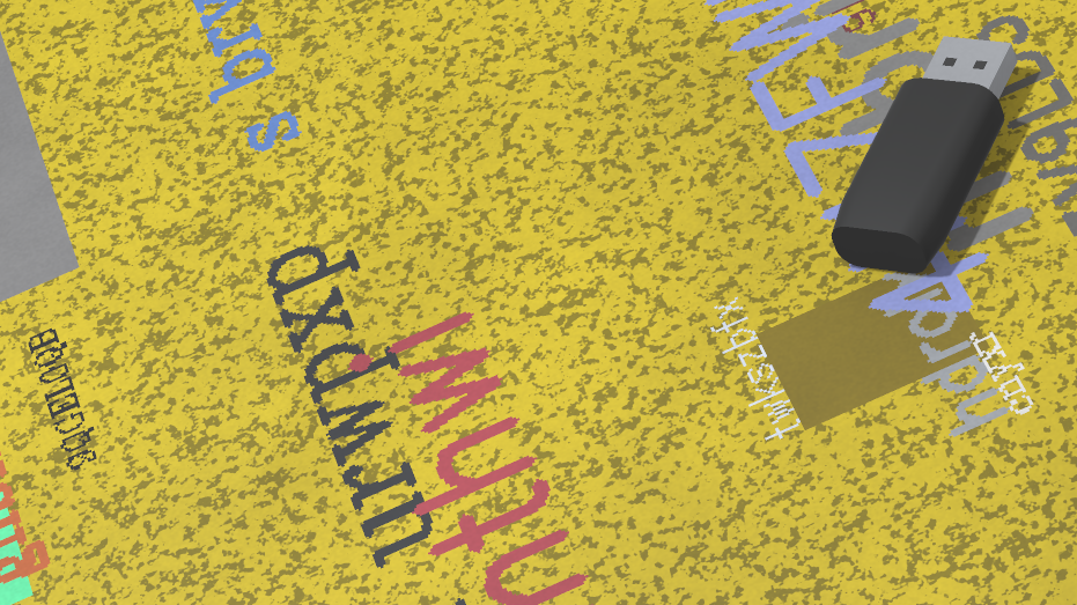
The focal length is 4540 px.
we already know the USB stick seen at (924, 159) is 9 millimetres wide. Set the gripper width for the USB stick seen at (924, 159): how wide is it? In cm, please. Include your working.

Real size = 0.9 cm (from the question)
Answer: 0.9 cm
